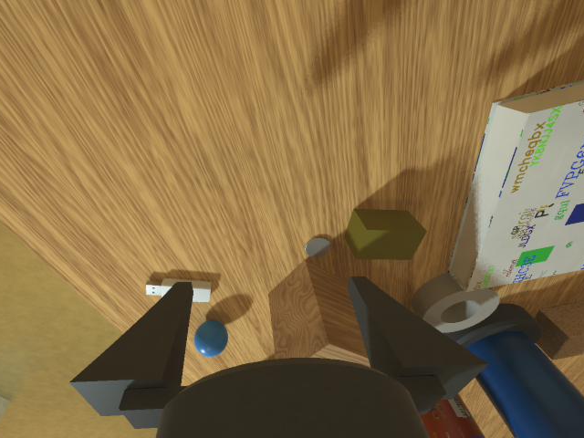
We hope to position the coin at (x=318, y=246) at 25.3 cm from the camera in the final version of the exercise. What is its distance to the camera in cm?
20.1 cm
